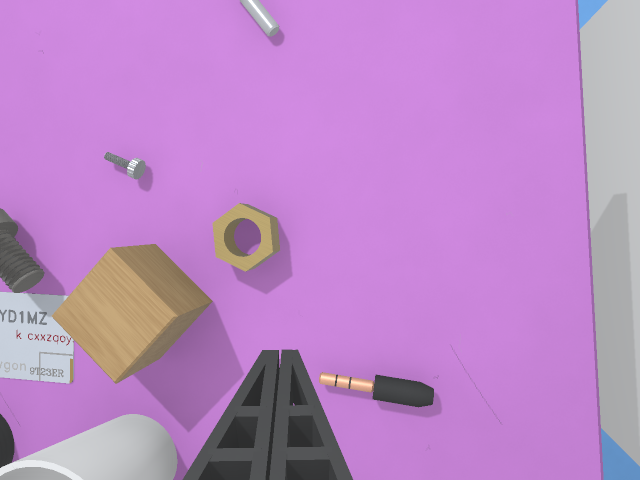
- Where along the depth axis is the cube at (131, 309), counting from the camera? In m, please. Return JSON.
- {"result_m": 0.237}
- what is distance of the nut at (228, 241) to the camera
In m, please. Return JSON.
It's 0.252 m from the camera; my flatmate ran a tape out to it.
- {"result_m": 0.252}
